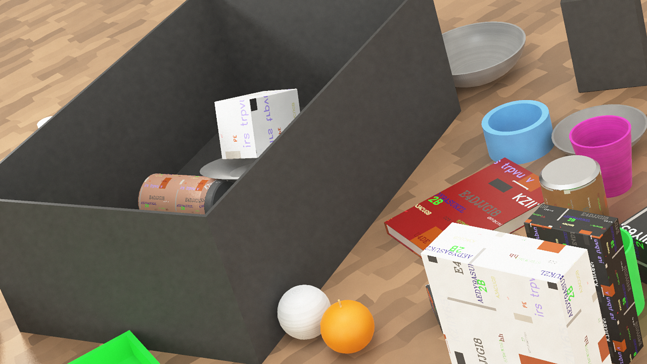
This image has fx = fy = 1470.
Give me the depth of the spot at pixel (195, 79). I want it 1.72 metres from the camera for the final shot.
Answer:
2.3 metres
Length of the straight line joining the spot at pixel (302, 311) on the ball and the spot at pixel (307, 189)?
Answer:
0.17 metres
